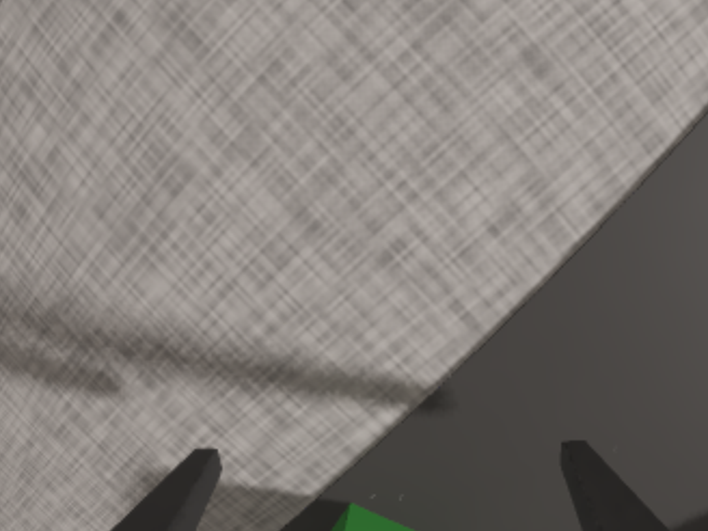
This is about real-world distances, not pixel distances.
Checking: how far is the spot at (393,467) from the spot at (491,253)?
roughly 6 cm
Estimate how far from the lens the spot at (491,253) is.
roughly 12 cm
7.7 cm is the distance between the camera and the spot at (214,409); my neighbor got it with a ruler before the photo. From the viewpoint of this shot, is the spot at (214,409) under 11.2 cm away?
yes
